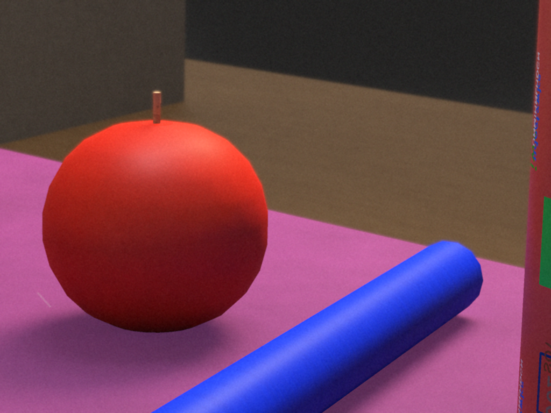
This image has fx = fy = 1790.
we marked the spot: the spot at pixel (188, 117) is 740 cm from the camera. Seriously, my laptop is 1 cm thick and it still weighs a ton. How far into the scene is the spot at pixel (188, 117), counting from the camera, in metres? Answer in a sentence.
It's 7.4 m away.
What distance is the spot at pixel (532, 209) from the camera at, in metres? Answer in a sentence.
The camera is 0.633 m from the spot at pixel (532, 209).
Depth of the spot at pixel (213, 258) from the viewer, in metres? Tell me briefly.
0.736 m from the camera.
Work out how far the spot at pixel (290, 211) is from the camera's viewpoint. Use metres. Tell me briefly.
Depth: 5.746 m.
